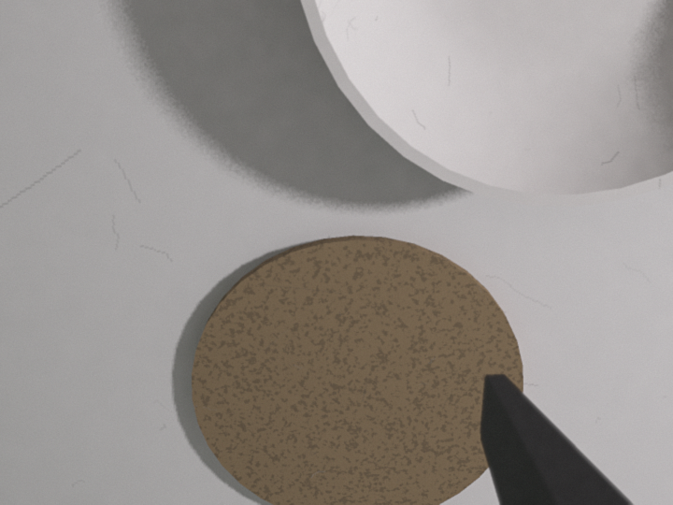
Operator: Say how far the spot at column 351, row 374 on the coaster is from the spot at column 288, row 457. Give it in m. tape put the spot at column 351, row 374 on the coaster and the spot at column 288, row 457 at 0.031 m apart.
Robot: 0.031 m.
